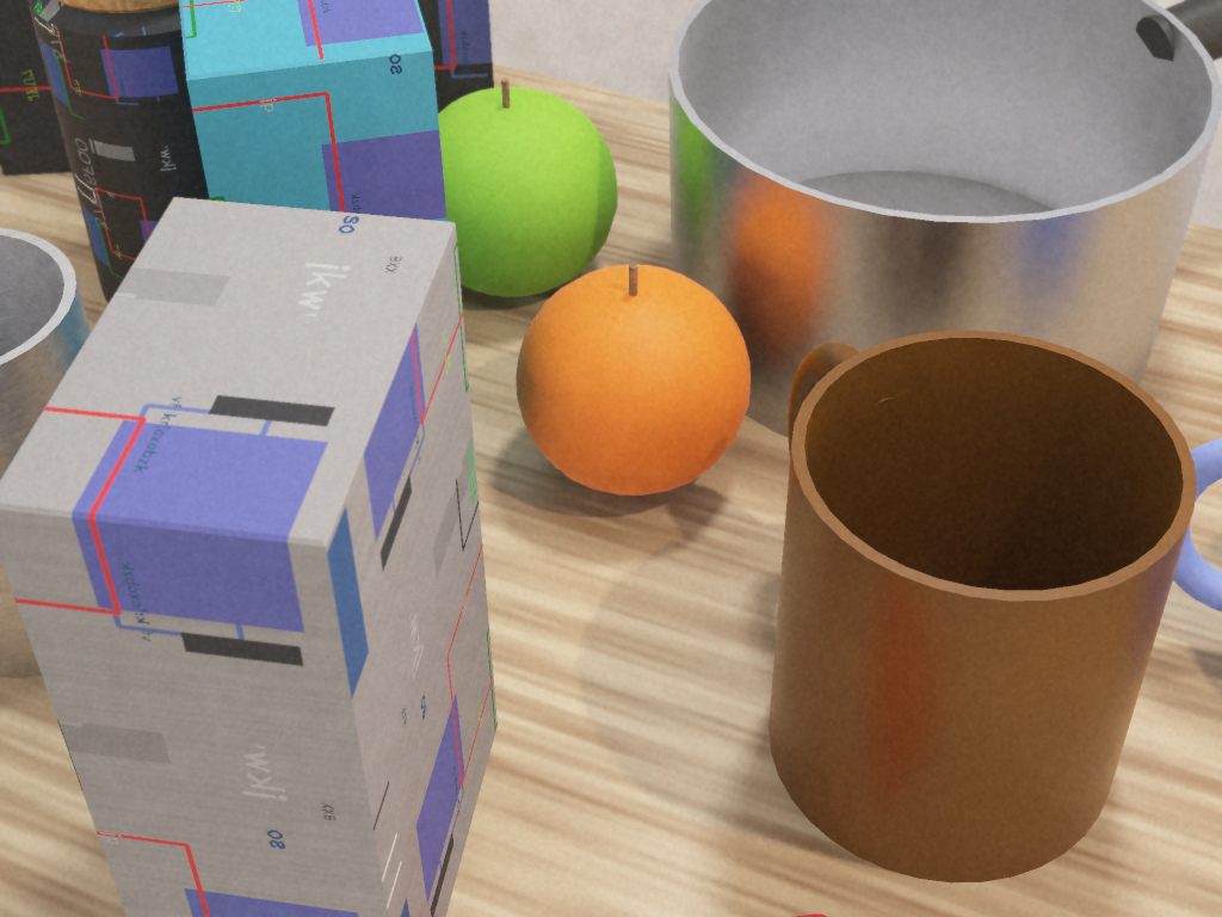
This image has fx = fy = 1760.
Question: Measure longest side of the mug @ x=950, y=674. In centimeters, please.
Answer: The longest visible dimension of the mug @ x=950, y=674 is 13.7 centimeters.

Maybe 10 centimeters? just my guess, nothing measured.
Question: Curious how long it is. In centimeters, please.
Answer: Along its longest axis, the mug @ x=950, y=674 measures 13.7 centimeters.

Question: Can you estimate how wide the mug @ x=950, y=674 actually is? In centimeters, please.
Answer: Measured across, the mug @ x=950, y=674 comes to 8.8 centimeters.

